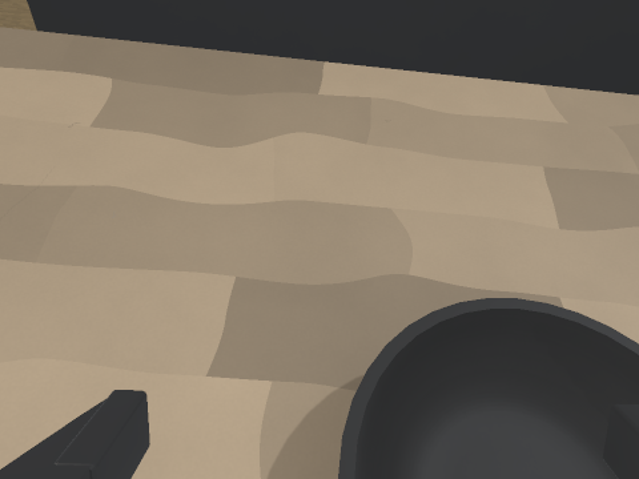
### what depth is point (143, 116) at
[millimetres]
184

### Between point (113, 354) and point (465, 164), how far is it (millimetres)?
132

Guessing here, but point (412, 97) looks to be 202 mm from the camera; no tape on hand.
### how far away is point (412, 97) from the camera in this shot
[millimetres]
210

